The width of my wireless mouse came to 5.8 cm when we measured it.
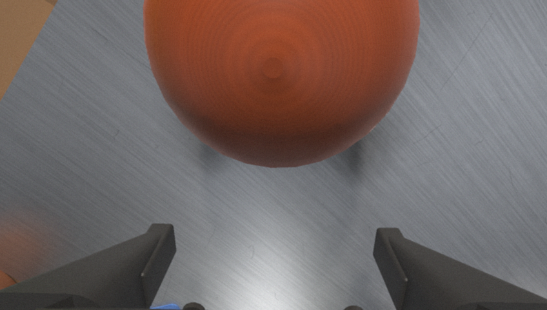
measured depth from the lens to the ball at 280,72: 5.3 cm
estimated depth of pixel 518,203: 14 cm
